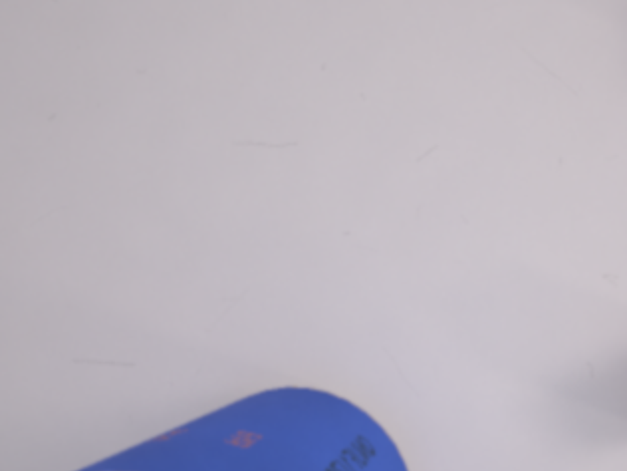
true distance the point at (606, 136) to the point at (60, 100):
0.176 m.
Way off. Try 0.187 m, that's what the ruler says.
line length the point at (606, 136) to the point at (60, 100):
0.187 m.
